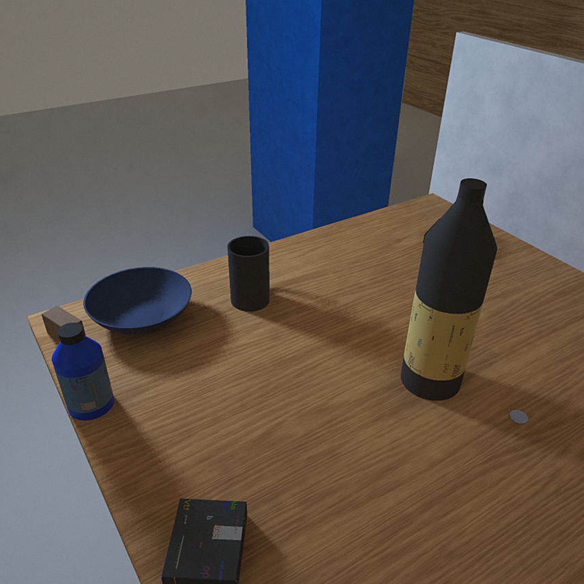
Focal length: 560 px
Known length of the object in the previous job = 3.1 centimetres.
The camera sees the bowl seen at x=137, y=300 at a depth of 98.1 centimetres.
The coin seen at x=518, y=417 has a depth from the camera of 77.1 centimetres.
